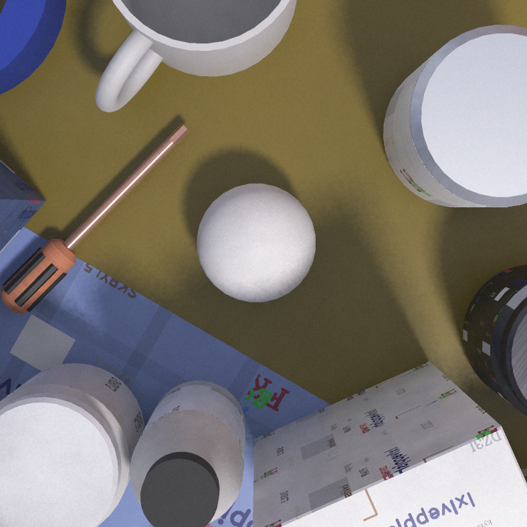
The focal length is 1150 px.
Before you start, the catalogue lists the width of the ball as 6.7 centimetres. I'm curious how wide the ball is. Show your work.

Actual span ≈ 6.7 cm (your figure)
So the width is 6.7 cm.
